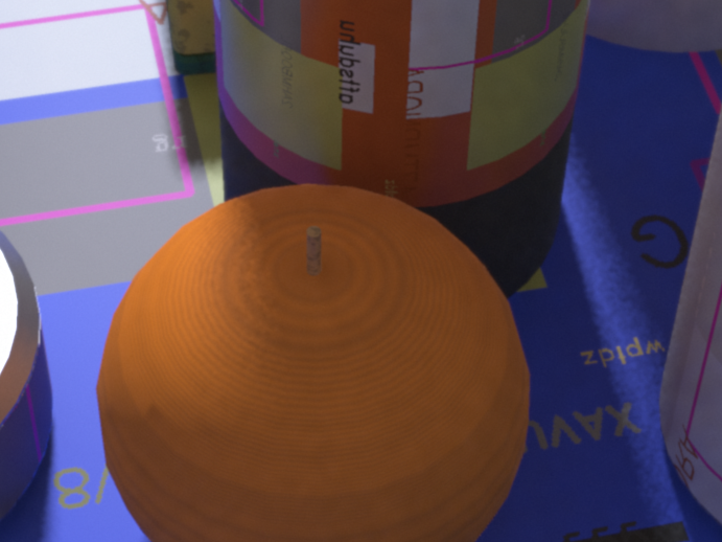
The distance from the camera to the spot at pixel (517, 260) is 17 inches.
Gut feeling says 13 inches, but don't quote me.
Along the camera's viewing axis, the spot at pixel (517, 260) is 17 inches out.
